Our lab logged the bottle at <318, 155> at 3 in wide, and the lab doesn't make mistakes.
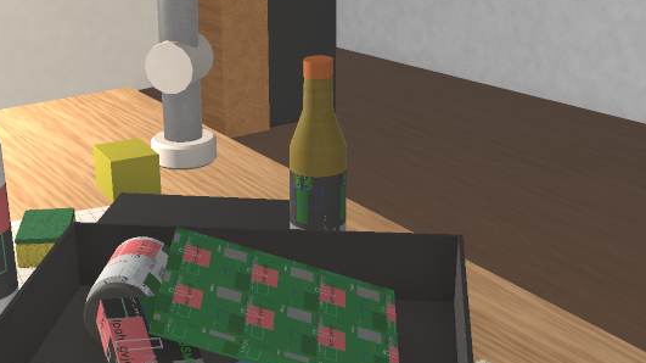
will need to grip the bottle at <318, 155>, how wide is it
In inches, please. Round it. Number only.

3

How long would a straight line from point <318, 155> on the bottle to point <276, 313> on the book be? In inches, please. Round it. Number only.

12

